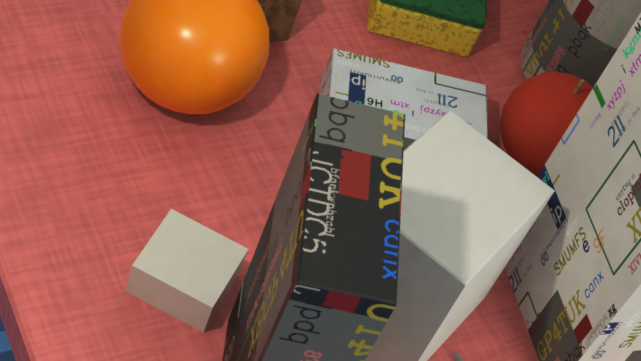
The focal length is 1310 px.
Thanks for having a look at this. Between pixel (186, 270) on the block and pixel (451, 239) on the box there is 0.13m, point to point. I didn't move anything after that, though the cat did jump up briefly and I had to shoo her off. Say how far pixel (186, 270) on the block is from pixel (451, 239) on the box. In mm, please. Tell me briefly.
130 mm, as you mentioned.
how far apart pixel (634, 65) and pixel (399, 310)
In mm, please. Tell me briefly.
Straight line: 153 mm.
